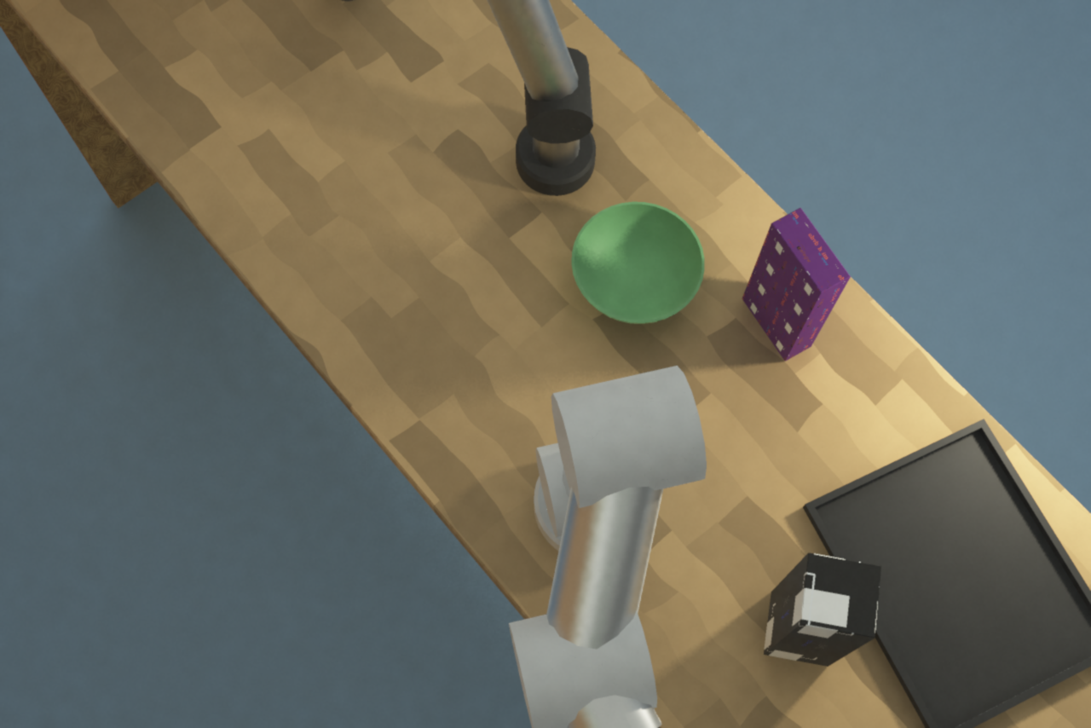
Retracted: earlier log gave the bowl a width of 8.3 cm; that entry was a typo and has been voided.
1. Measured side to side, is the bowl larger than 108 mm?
yes
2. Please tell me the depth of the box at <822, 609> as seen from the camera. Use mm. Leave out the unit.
1164
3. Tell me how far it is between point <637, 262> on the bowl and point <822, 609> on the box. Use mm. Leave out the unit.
489
